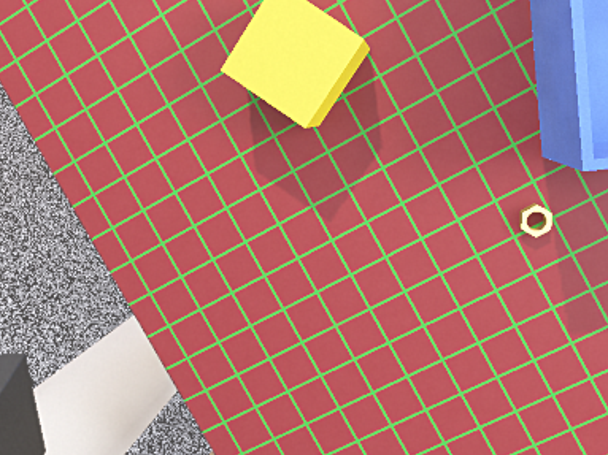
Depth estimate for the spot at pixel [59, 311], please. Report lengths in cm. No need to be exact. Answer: 82cm
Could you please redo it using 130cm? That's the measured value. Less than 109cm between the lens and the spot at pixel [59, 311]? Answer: No
